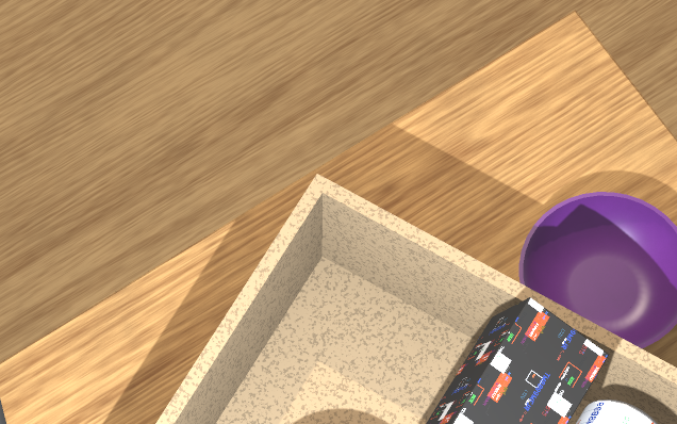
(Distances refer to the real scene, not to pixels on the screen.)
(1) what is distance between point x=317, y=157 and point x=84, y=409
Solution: 3.6 ft
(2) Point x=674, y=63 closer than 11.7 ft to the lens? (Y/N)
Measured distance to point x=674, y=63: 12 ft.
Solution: N
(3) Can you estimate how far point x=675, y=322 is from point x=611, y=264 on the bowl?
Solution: 0.3 ft
